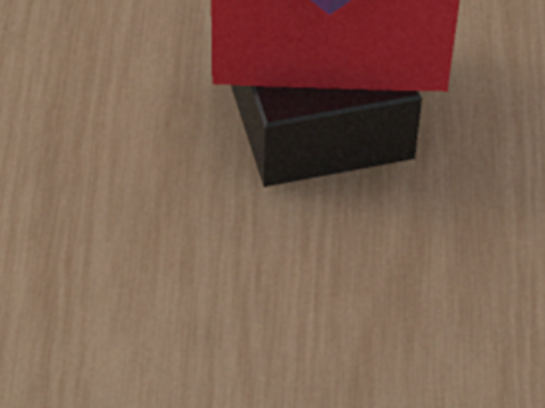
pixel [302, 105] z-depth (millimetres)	644
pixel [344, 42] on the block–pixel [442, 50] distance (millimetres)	33
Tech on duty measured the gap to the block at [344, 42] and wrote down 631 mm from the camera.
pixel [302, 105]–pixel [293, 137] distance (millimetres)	12
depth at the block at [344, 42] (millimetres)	631
